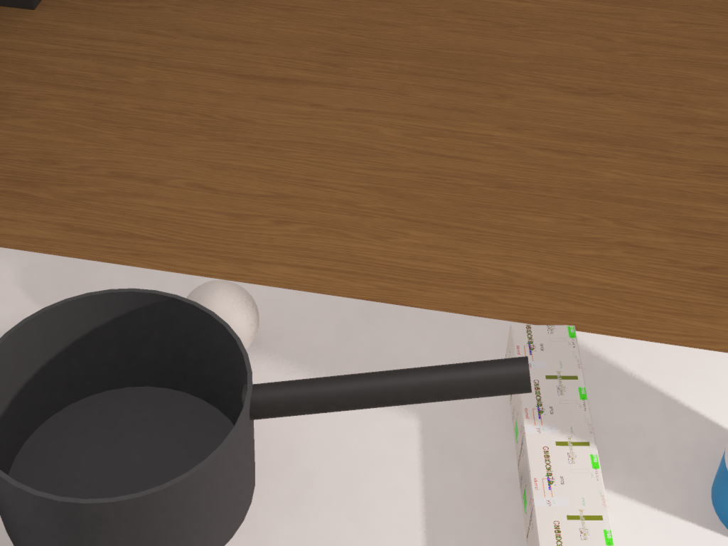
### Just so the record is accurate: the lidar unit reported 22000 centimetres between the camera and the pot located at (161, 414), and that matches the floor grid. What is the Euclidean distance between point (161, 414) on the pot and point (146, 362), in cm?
roughly 3.7 centimetres

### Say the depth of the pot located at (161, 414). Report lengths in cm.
It looks closer to 81.4 centimetres, so I'd double-check that 22000 centimetres.

